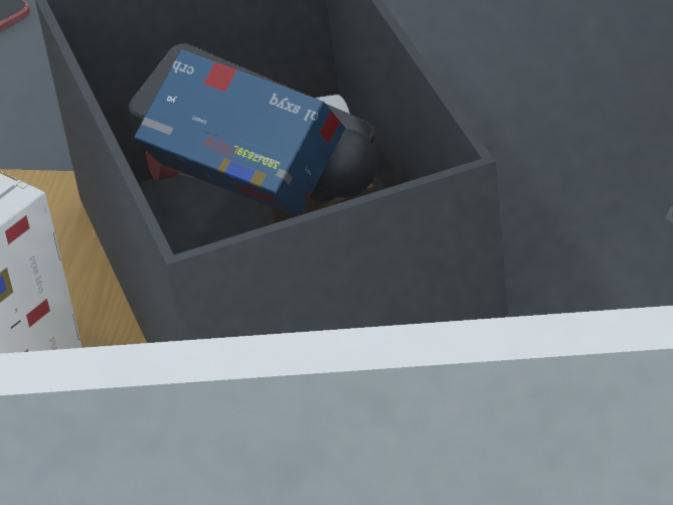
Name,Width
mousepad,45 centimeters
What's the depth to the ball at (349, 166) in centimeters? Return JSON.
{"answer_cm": 149}
